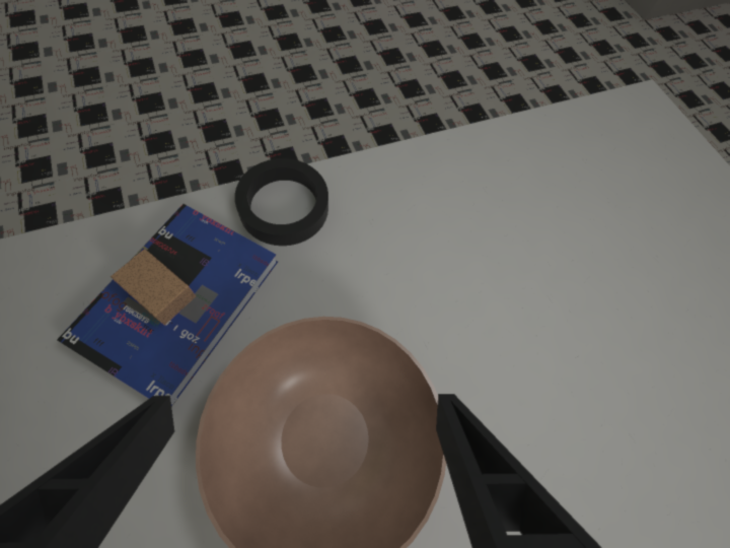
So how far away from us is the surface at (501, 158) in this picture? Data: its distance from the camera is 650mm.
The stated value is 650mm.
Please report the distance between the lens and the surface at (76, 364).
466mm from the camera.
